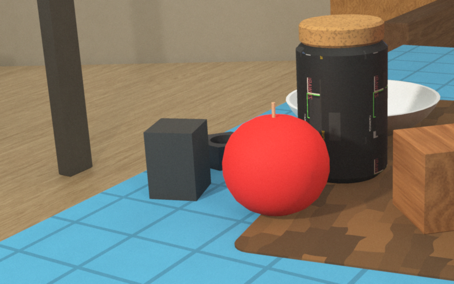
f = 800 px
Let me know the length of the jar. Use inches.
5.1
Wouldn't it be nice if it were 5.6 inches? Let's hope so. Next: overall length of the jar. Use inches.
5.1
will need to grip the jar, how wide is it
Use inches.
2.6
